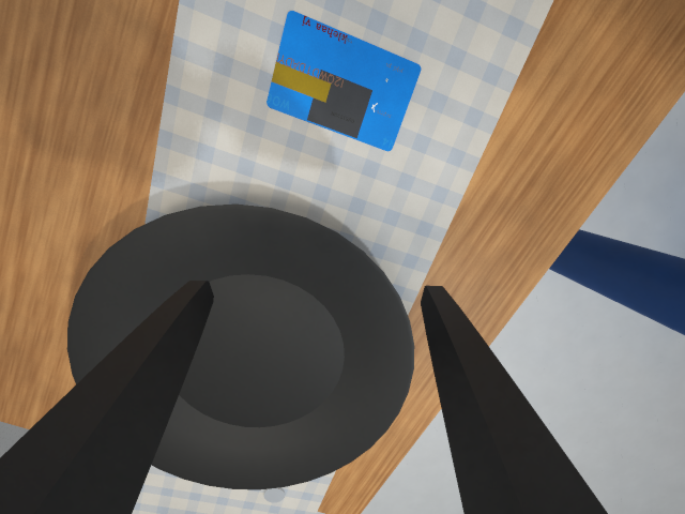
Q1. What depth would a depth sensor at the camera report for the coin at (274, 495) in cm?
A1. approx. 29.5 centimeters

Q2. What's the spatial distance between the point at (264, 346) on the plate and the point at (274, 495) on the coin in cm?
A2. approx. 17.5 centimeters

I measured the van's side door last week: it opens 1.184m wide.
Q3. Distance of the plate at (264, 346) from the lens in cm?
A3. approx. 23.8 centimeters

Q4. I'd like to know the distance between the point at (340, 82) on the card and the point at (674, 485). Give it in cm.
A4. approx. 238.2 centimeters

